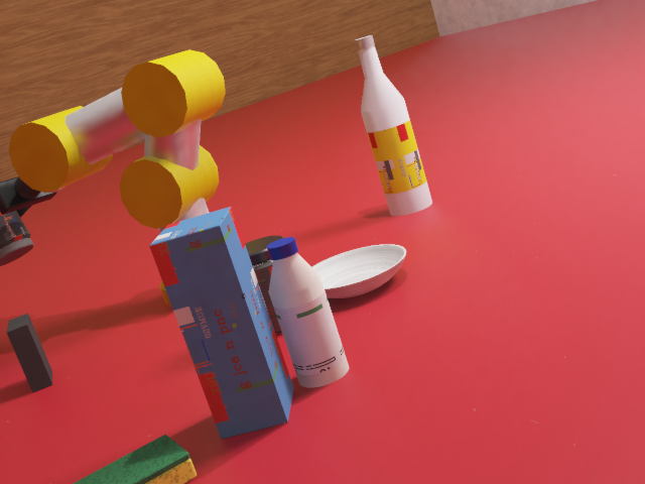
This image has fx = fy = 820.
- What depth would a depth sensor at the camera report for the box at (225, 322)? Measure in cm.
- Somewhere near 75.9 cm.
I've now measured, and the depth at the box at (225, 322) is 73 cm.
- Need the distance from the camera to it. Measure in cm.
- That's 73 cm.
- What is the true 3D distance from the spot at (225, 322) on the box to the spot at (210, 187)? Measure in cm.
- Straight line: 53.4 cm.
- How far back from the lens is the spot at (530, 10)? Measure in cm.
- The camera is 485.5 cm from the spot at (530, 10).
